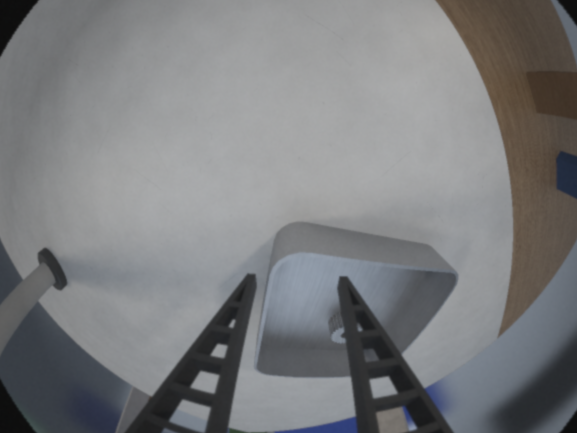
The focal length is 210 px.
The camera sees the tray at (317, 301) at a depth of 0.22 meters.
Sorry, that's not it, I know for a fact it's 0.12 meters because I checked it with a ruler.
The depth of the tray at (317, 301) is 0.12 meters.
